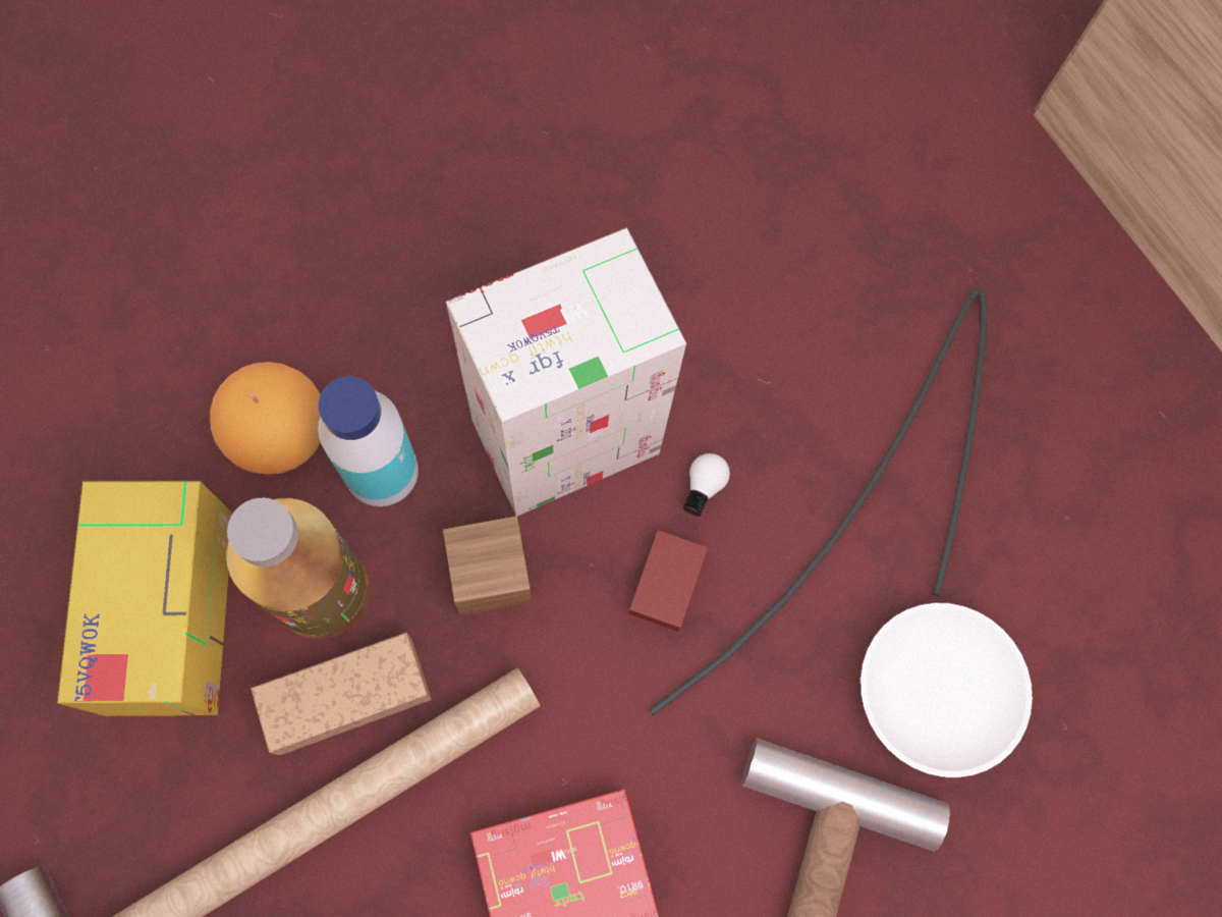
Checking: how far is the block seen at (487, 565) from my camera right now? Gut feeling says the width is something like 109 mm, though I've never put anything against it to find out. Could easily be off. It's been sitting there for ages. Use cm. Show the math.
True size: about 4.1 cm
Opposite edges: (450, 572), (523, 559)
Apparent size = sqrt((523 - 450)^2 + (572 - 559)^2) = 74 px
Focal length: about 1260 px
Depth = focal length * true size / apparent size = 1260 * 4.1 / 74 = 69.8 cm
